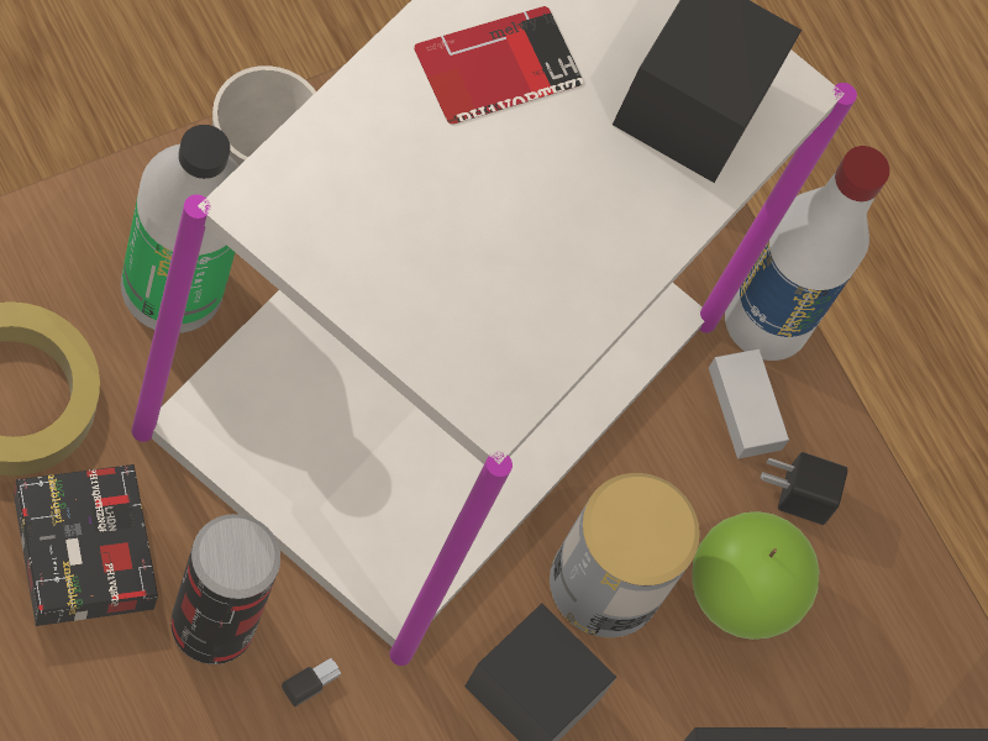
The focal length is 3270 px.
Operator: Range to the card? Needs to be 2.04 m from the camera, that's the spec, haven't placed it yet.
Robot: 1.87 m
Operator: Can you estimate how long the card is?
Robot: 0.08 m
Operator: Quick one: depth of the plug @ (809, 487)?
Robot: 2.13 m
